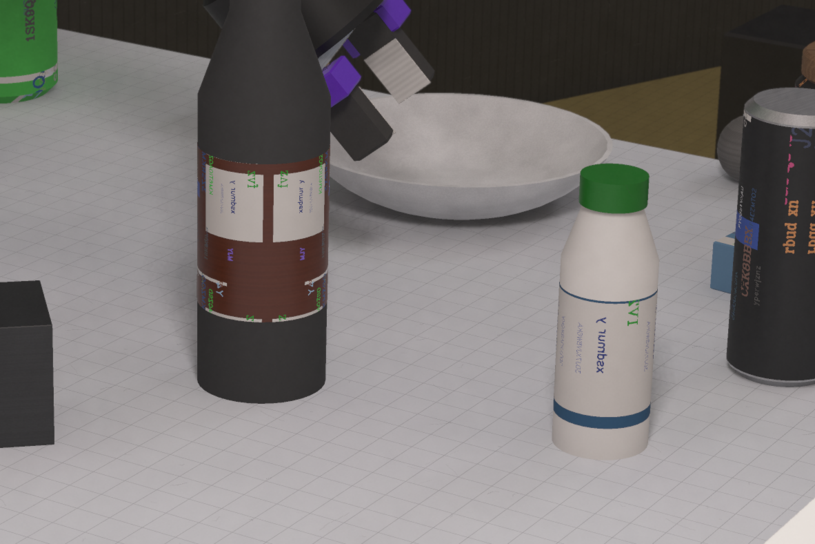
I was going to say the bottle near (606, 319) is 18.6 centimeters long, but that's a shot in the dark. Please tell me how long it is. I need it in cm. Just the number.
13.1

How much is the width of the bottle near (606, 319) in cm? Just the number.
4.3

